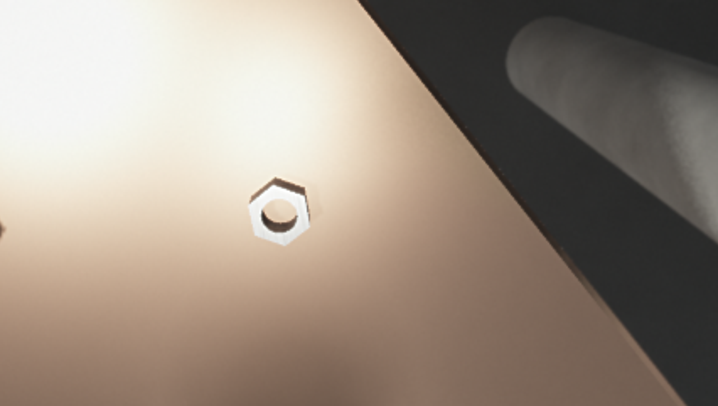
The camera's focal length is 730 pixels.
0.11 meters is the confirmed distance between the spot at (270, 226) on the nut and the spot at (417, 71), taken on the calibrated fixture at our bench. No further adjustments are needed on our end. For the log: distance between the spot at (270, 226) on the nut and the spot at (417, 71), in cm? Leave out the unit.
11

